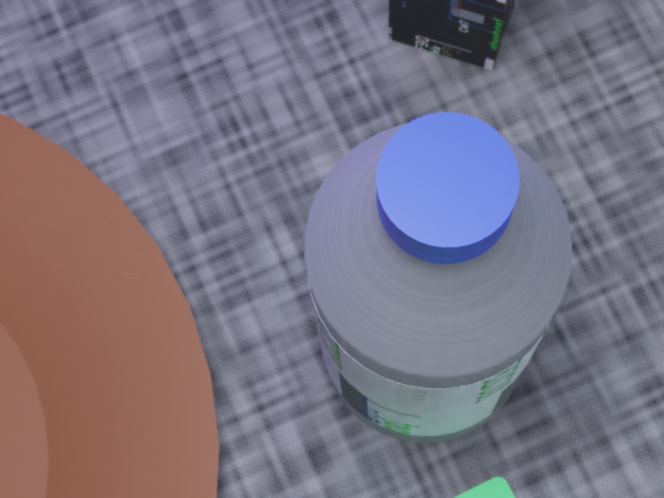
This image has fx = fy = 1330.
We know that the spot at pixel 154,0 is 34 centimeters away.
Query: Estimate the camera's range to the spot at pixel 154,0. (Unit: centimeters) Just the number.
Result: 34
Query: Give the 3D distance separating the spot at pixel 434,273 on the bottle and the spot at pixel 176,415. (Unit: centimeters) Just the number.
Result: 10.7
